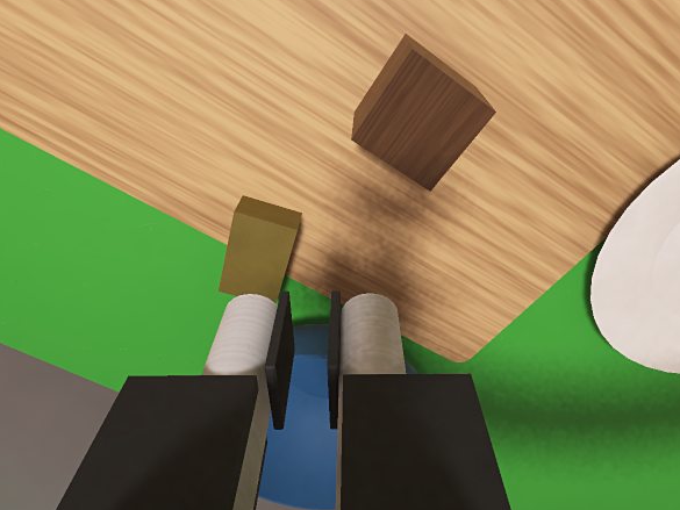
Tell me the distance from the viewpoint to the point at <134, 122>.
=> approx. 304 millimeters
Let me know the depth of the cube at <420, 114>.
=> approx. 237 millimeters
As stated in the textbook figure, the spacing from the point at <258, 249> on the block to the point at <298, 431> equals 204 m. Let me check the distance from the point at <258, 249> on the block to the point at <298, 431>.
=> About 204 millimeters, going by the photo. Is 204 m a typo?
